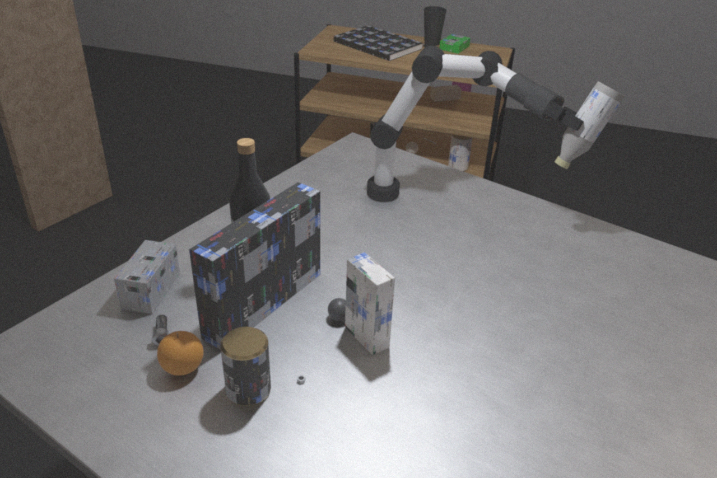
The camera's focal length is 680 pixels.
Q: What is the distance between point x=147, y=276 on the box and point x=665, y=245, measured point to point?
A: 43.2 in
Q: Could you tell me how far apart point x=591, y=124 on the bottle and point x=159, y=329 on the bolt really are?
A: 36.5 in
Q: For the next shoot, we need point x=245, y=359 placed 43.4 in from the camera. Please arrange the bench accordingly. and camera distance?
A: 40.6 in
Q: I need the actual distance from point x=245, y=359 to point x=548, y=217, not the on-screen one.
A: 33.9 in
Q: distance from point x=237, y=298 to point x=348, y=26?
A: 122.5 in
